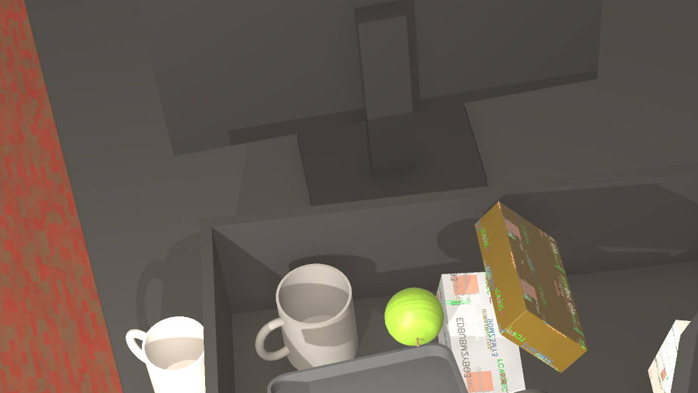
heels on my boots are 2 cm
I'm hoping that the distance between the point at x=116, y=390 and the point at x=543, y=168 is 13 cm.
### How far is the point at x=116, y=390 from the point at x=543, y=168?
The distance is about 105 cm.

